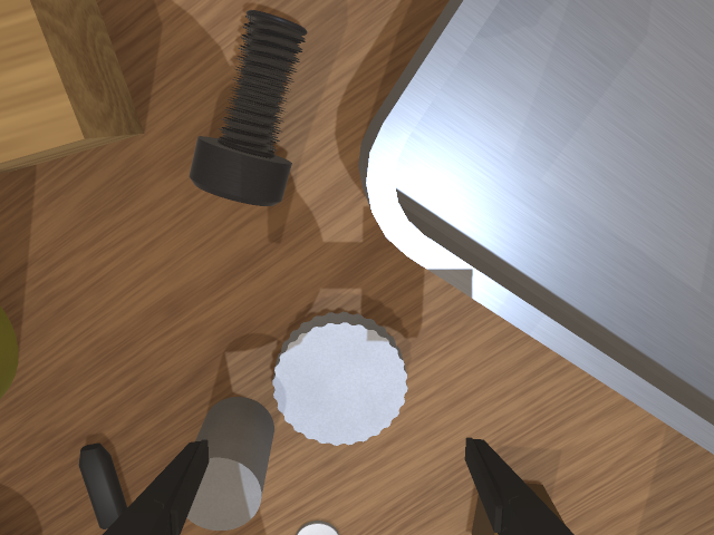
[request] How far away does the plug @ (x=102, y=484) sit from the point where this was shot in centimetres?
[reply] 22.4 centimetres.
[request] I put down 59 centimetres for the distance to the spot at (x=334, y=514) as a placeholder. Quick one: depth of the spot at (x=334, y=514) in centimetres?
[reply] 24 centimetres.
